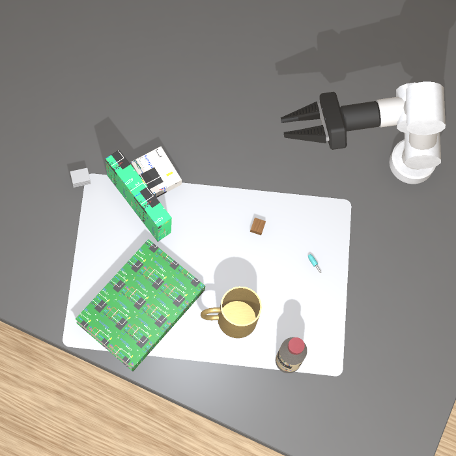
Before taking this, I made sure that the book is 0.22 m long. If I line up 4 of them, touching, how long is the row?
0.88 m
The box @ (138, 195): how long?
approx. 0.19 m
